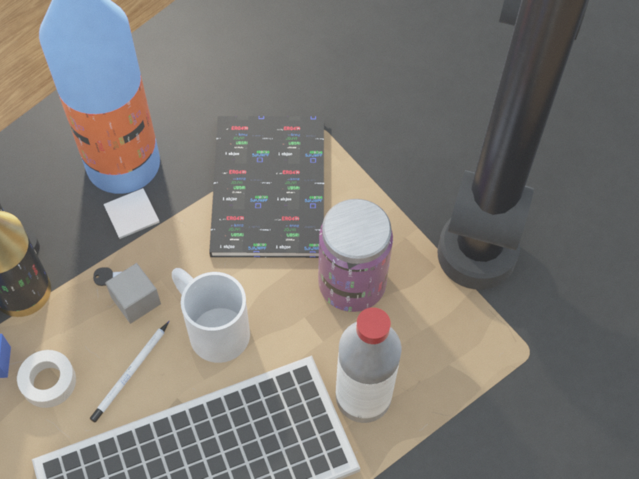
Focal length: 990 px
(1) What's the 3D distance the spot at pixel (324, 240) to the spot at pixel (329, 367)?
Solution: 14.8cm
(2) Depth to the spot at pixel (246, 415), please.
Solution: 100.2cm
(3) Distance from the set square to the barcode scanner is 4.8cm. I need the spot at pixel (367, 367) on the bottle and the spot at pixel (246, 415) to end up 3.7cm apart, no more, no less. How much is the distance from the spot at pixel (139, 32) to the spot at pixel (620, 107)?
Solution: 61.4cm
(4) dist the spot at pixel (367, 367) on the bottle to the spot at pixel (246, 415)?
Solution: 16.9cm
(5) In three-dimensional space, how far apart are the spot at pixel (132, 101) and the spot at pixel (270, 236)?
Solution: 21.4cm
